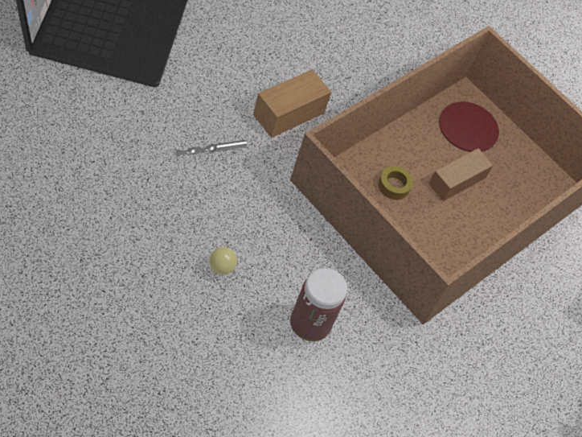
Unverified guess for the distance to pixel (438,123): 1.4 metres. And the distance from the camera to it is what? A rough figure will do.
about 1.7 metres

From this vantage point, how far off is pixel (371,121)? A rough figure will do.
about 1.7 metres

